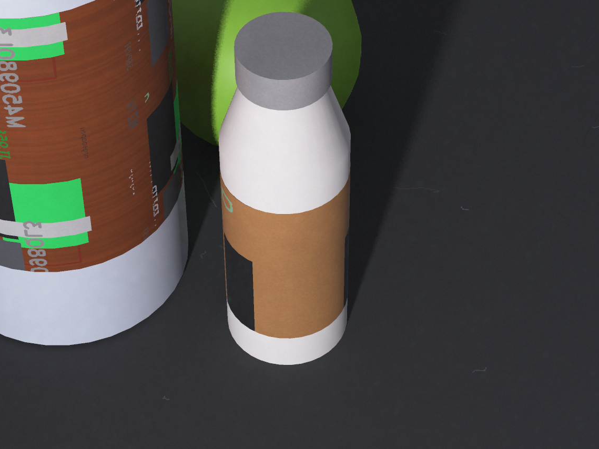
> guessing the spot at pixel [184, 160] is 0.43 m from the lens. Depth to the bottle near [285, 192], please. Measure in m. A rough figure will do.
0.63 m.
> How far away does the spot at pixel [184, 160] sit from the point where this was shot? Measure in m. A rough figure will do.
0.76 m.
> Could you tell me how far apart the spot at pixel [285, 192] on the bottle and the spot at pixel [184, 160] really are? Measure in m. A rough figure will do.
0.14 m.
